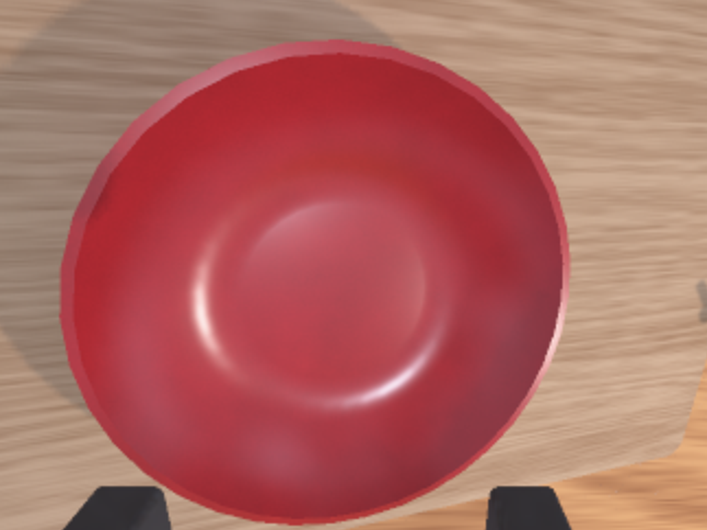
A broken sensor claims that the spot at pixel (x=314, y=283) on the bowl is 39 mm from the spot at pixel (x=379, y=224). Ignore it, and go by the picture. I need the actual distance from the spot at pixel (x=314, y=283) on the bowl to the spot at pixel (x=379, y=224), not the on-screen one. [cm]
3.2 cm
